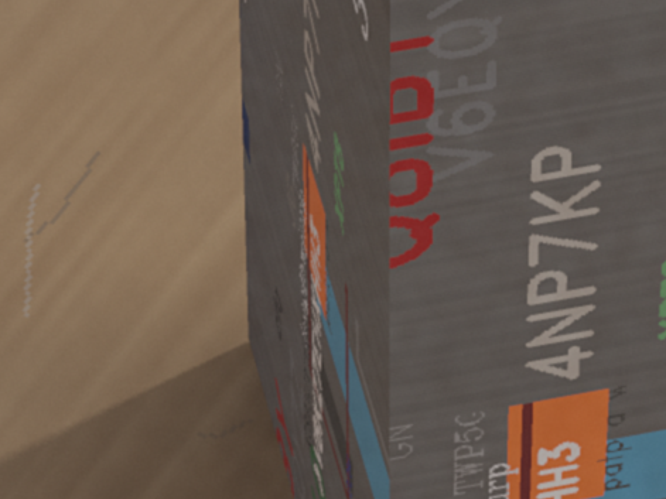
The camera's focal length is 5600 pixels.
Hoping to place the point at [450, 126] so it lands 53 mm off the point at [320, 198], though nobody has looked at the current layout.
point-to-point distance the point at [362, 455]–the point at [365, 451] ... 3 mm
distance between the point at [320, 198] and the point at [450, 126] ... 66 mm
